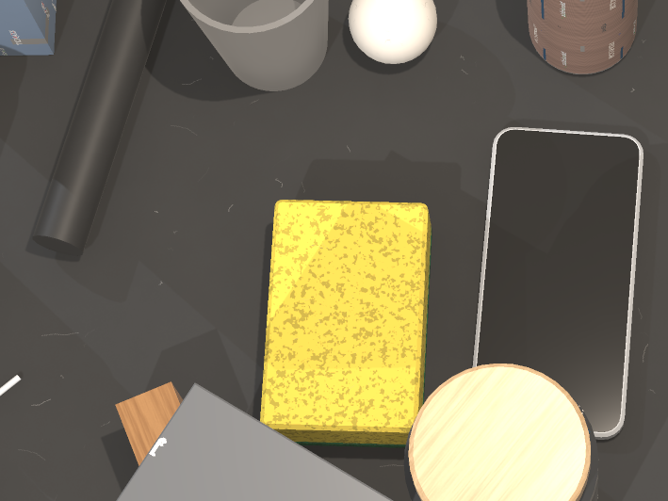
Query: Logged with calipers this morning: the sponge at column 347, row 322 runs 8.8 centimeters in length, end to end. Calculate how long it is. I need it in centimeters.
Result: 8.8
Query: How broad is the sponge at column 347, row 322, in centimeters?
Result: 5.7
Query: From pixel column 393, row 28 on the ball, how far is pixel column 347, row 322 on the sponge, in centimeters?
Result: 11.2
